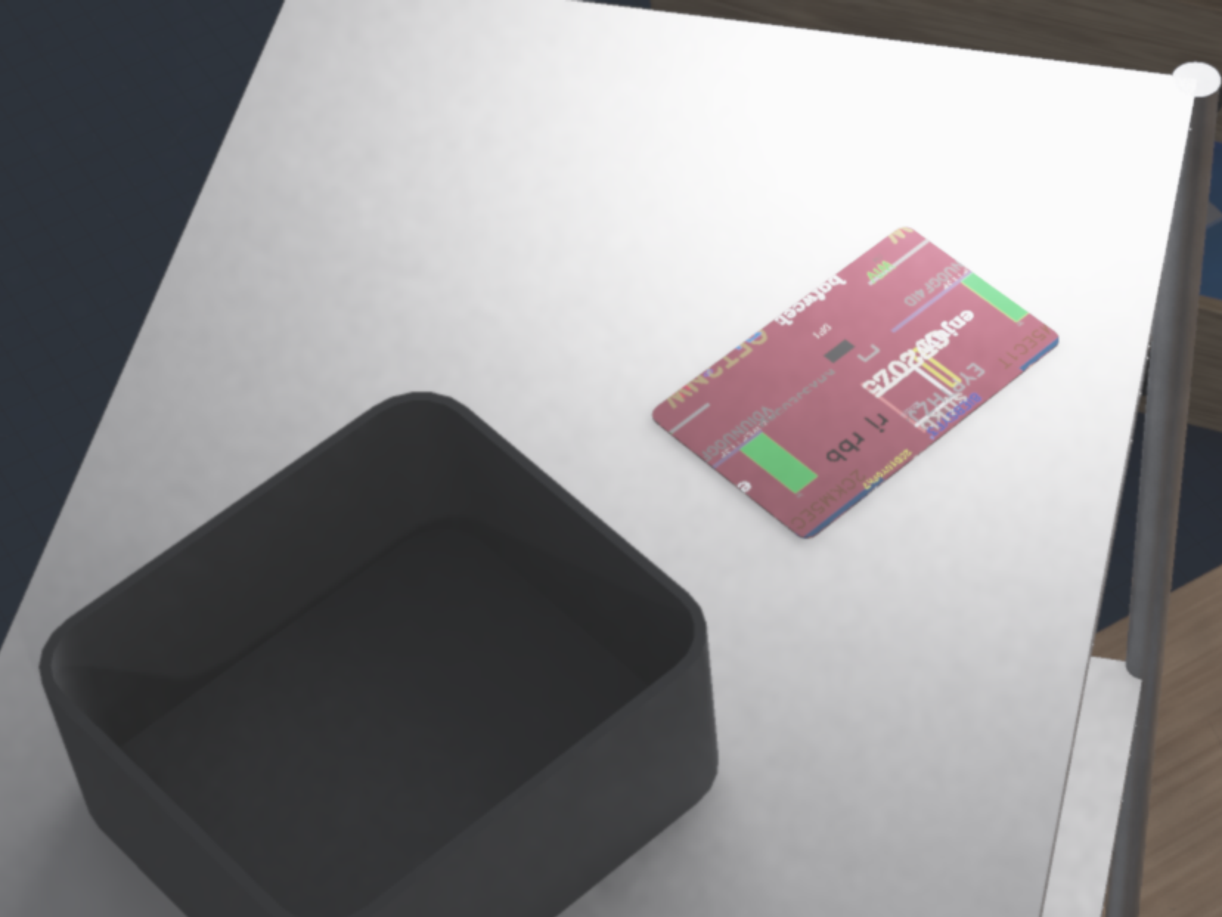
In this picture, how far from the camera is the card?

Approx. 30.5 in

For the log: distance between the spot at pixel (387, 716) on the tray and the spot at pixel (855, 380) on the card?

Approx. 5.5 in

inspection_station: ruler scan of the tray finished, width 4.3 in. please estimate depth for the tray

Approx. 25.7 in

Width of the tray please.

4.3 in

